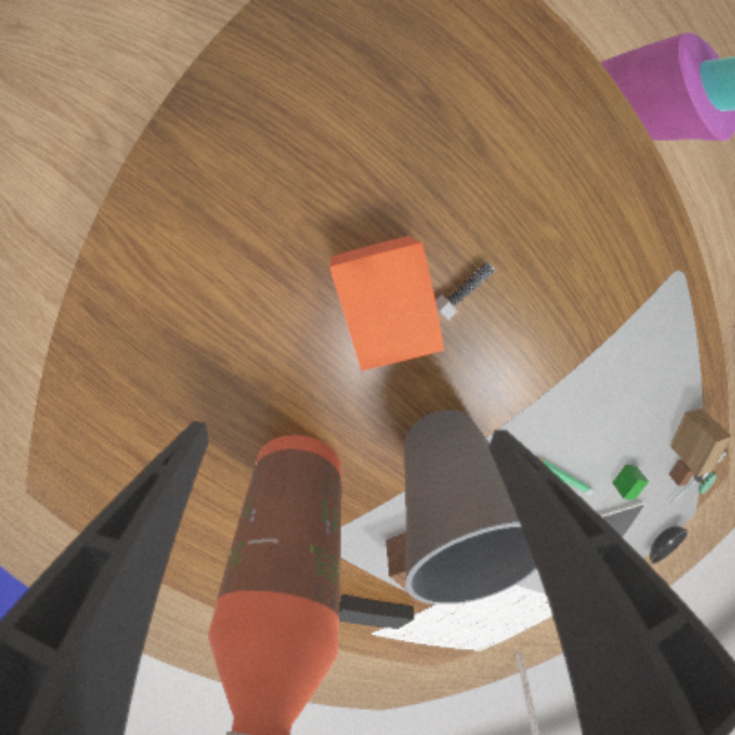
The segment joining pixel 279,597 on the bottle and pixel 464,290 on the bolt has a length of 0.181 m.
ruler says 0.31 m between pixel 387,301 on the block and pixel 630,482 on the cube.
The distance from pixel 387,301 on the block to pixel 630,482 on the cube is 0.31 m.
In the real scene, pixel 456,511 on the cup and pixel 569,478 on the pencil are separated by 0.189 m, point to point.
